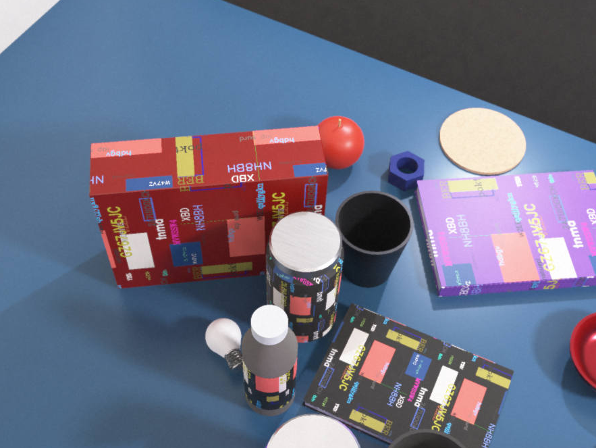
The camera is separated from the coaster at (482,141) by 943 millimetres.
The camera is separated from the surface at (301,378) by 765 millimetres.
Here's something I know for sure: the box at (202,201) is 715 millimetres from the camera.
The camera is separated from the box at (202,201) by 715 millimetres.
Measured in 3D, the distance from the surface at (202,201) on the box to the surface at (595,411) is 423 millimetres.
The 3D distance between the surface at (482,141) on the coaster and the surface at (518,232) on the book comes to 144 millimetres.
